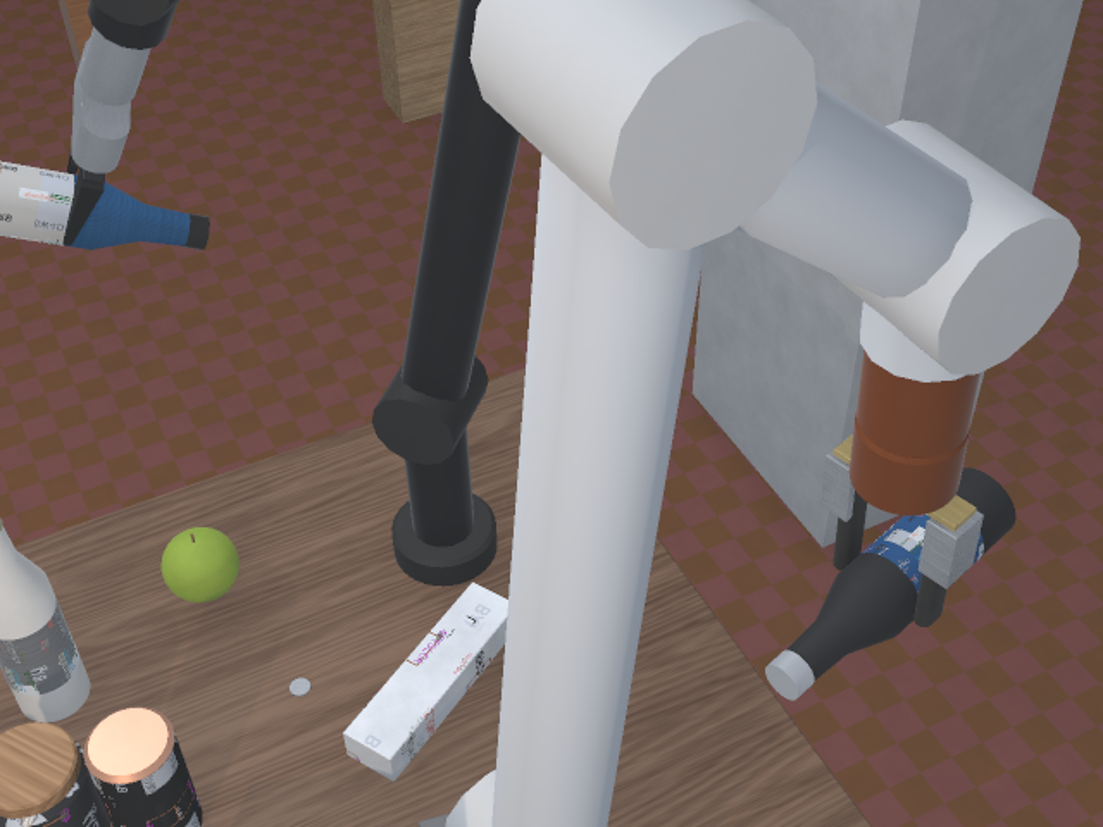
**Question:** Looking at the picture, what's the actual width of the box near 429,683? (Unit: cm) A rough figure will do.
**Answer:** 6 centimetres

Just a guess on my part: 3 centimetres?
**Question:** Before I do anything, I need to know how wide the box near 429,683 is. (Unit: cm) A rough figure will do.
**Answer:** 6 centimetres

